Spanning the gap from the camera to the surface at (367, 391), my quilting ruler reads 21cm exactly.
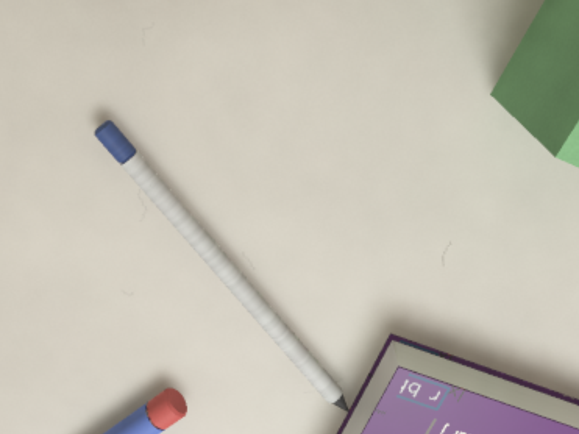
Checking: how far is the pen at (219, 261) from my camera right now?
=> 18.9cm
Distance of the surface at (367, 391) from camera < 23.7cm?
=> Yes
